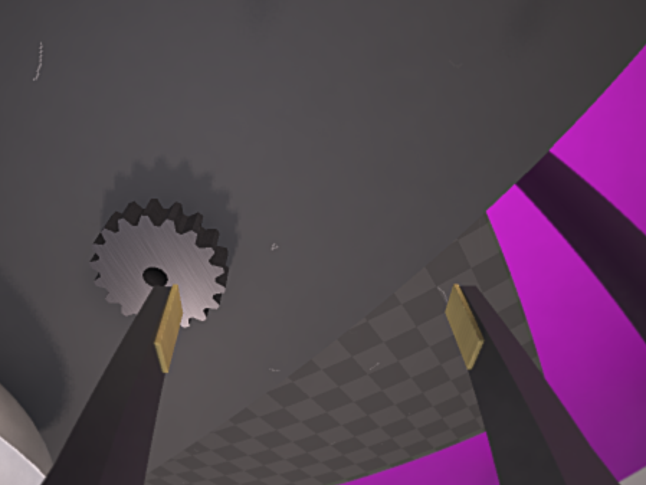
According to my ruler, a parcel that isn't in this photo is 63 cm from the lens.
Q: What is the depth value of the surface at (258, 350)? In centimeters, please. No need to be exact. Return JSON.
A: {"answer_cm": 21}
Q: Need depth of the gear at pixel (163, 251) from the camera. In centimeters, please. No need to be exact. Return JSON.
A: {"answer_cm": 16}
